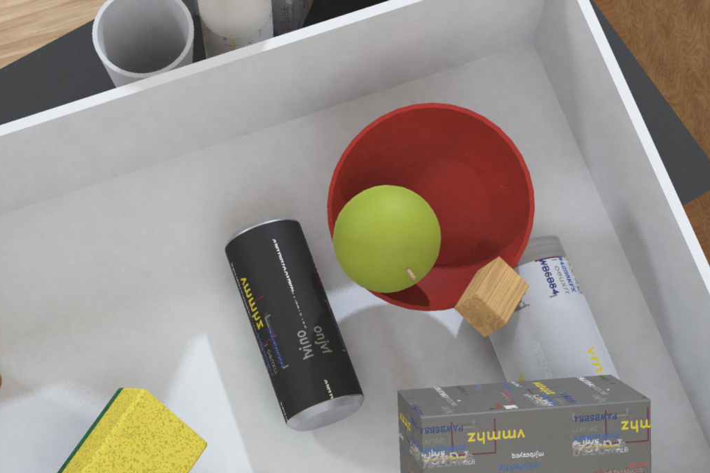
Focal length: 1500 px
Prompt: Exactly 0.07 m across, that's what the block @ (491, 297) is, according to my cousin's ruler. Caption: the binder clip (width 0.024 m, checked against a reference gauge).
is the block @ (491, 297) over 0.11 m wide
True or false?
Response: False.

